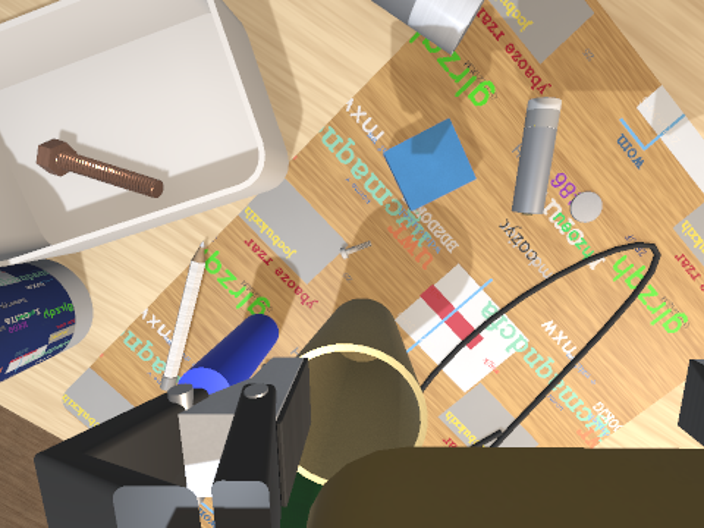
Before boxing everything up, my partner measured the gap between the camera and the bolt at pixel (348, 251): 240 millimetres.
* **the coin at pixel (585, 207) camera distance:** 224 millimetres
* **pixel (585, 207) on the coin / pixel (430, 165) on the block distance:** 106 millimetres
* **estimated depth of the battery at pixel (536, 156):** 207 millimetres
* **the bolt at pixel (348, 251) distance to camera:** 240 millimetres
